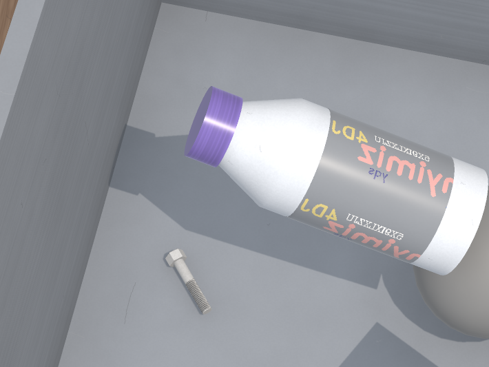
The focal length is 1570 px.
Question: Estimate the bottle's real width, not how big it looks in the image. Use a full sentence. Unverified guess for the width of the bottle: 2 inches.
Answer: The width of the bottle is 1.8 inches.

